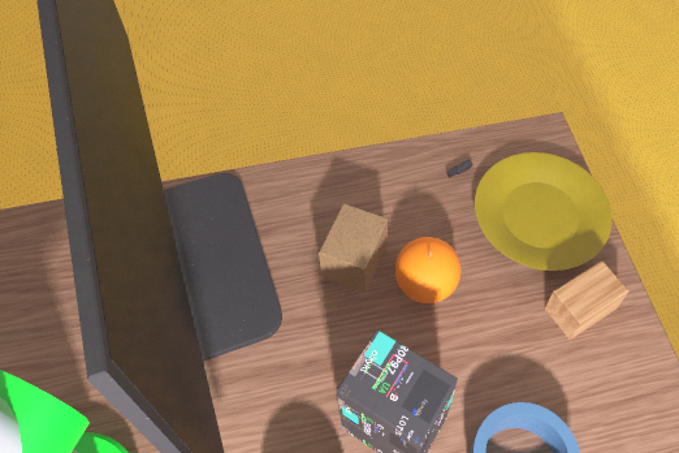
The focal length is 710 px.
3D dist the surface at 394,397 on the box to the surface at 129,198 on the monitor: 27.8 cm
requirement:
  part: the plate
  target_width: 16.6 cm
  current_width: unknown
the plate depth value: 85.2 cm
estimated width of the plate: 15.8 cm
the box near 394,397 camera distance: 60.2 cm
